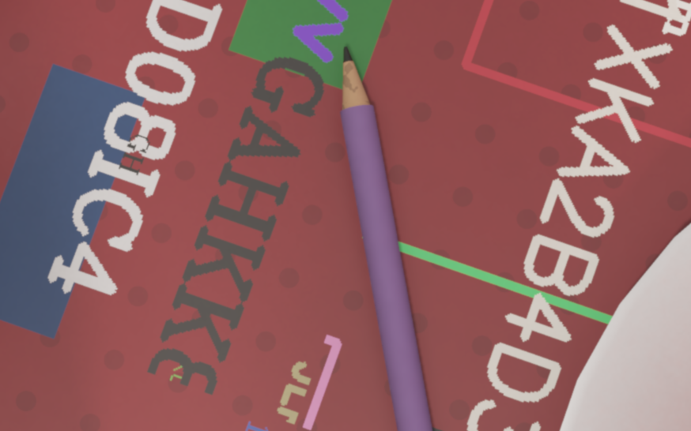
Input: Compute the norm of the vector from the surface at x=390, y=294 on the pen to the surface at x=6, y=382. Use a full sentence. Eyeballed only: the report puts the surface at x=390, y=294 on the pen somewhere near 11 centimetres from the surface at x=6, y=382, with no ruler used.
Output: The surface at x=390, y=294 on the pen and the surface at x=6, y=382 are 9.6 centimetres apart.
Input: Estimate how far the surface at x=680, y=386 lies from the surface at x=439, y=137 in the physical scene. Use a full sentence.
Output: In the real scene, the surface at x=439, y=137 and the surface at x=680, y=386 are separated by 8.6 centimetres, point to point.
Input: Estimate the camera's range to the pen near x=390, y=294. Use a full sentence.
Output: The pen near x=390, y=294 has a depth from the camera of 79.1 centimetres.
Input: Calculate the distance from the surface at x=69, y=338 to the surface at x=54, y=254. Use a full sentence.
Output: The 3D distance between the surface at x=69, y=338 and the surface at x=54, y=254 comes to 2.1 centimetres.
